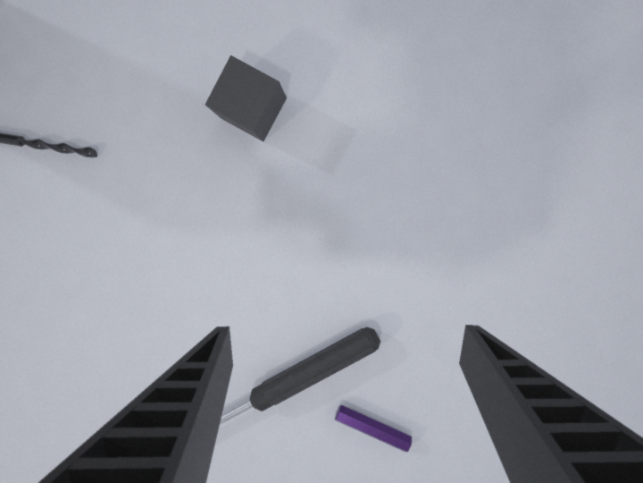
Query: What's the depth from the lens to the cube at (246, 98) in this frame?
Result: approx. 0.203 metres
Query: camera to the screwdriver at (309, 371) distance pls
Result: approx. 0.219 metres
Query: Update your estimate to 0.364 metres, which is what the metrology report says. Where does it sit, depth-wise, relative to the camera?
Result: 0.364 metres
